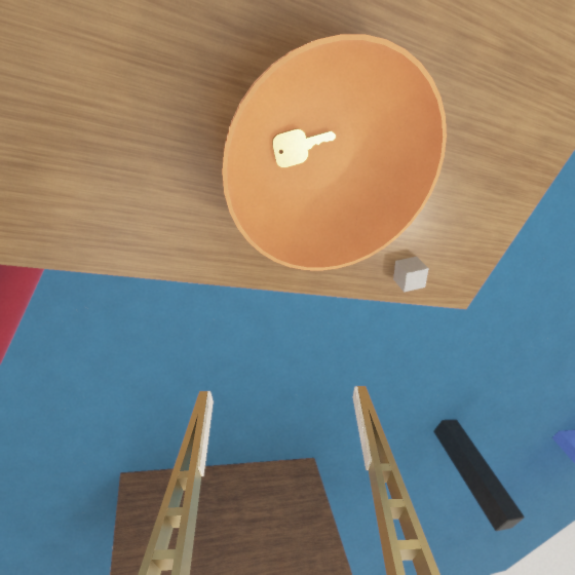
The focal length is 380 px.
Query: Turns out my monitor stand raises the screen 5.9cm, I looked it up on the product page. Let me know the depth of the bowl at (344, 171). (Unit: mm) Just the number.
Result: 339
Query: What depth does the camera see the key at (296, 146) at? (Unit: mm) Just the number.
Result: 310
